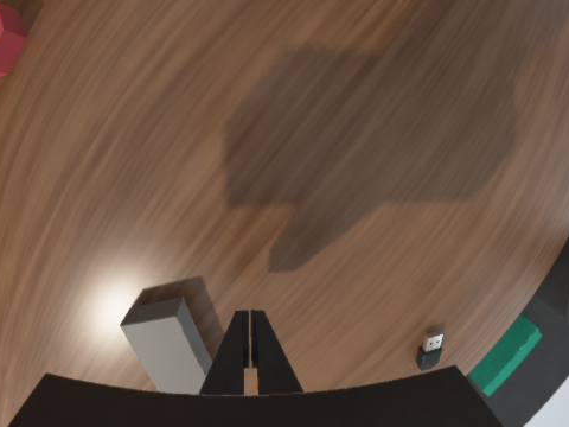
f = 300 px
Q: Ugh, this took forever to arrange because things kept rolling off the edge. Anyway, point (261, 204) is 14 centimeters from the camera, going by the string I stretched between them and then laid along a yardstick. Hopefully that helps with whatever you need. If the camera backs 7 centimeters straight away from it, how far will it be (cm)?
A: 21 centimeters
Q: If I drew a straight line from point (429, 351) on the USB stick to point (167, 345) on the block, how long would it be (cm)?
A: 16 centimeters
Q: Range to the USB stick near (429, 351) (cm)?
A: 17 centimeters
